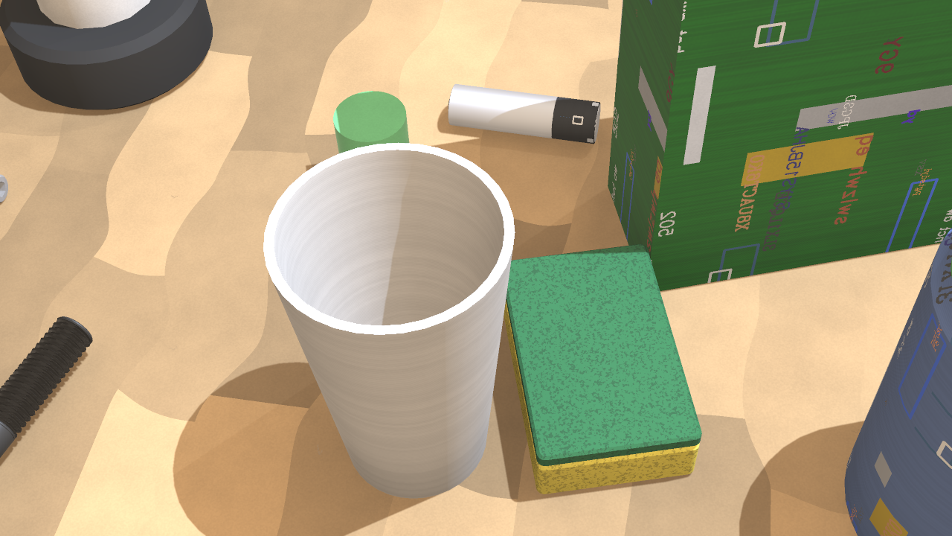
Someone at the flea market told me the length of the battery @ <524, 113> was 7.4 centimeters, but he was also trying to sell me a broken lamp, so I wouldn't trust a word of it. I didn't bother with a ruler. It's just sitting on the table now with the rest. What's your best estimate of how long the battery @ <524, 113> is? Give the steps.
Depth ≈ 50.9 cm
Endpoints: (449, 104), (598, 123)
Size in pixels = sqrt((598 - 449)^2 + (123 - 104)^2) = 150 px
Focal length ≈ 1180 px
Physical size = depth * size in pixels / focal length = 50.9 * 150 / 1180 = 6.5 cm
